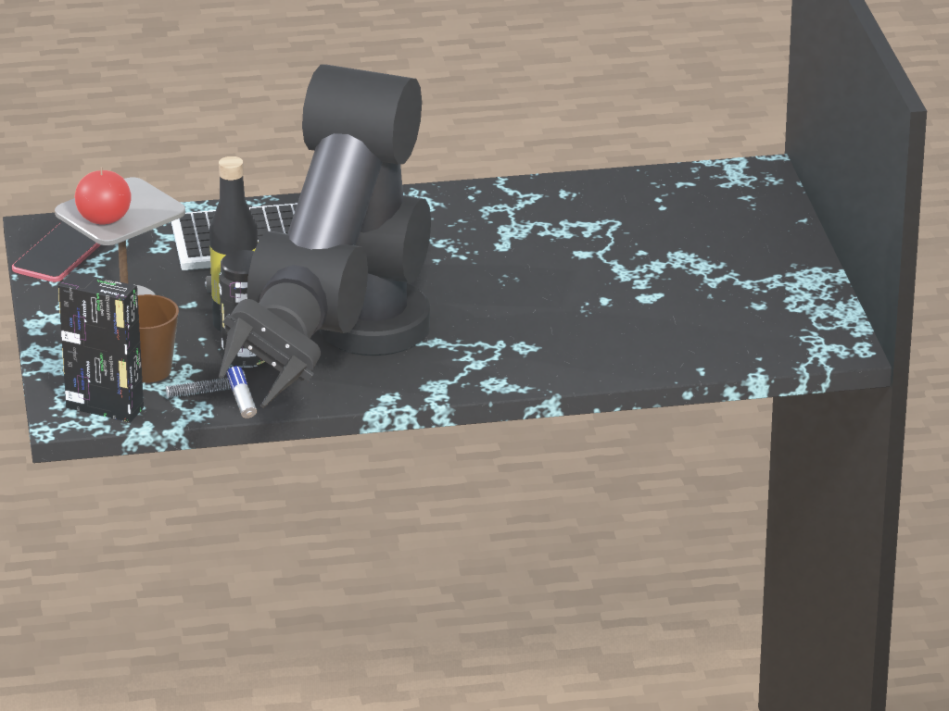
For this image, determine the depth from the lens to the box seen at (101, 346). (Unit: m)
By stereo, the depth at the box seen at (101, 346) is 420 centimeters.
4.2 m
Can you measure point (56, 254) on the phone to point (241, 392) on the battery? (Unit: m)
~0.61 m
